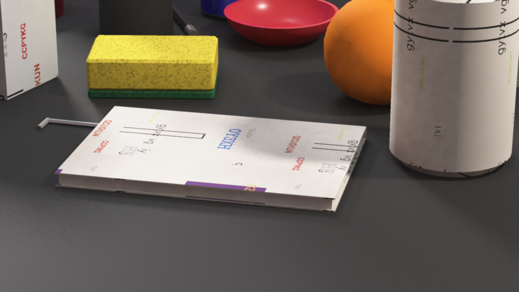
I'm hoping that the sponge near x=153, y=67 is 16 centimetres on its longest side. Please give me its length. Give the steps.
Depth: about 103.0 cm
Edge pixels: (86, 66), (217, 67)
Apparent size = sqrt((217 - 86)^2 + (67 - 66)^2) = 131 px
Focal length: about 1450 px
Real size = depth * apparent size / focal length = 103.0 * 131 / 1450 = 9.3 cm
